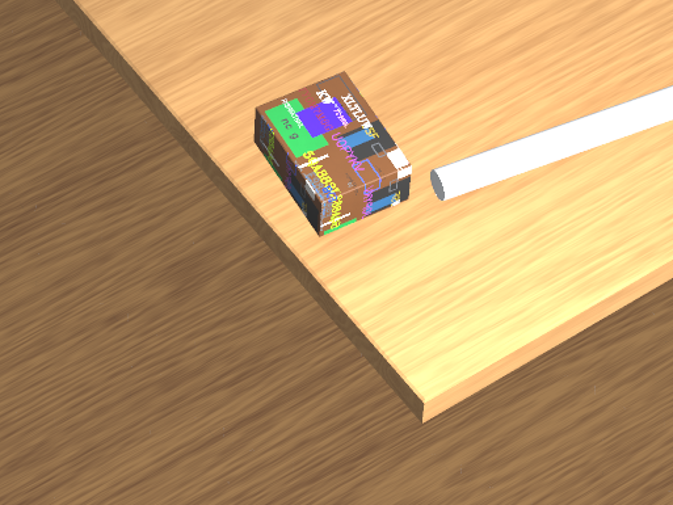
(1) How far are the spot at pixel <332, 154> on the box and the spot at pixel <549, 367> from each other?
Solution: 1.1m
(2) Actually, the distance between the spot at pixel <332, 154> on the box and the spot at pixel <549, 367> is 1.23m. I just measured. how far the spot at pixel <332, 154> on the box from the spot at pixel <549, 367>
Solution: 1.23m
